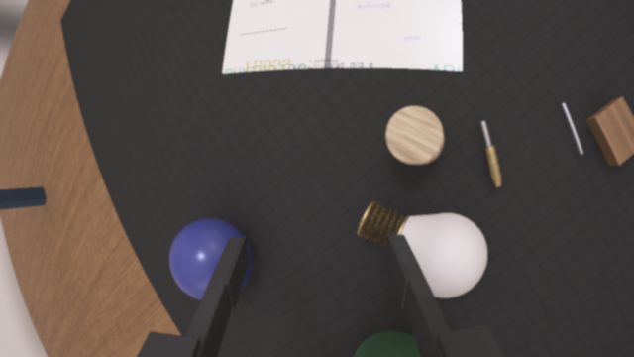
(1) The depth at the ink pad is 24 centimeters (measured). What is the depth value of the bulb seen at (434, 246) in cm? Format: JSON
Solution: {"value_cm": 16.9}
